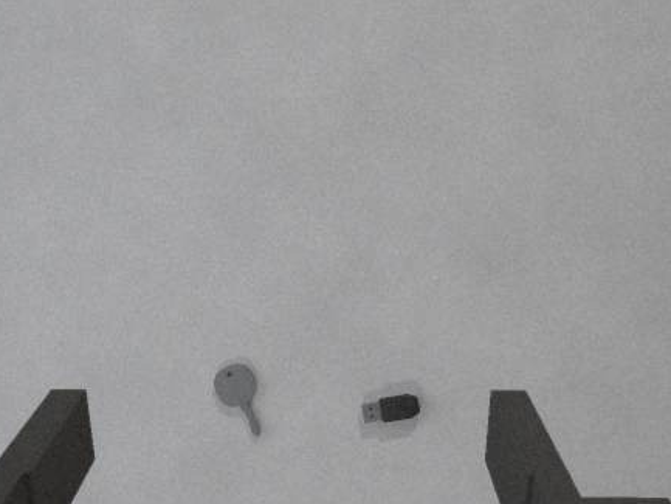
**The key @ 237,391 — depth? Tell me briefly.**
About 45.6 cm.

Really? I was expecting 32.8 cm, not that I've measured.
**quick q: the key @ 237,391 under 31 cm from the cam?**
No

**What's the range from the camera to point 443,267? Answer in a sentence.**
I'd estimate 45.3 cm.

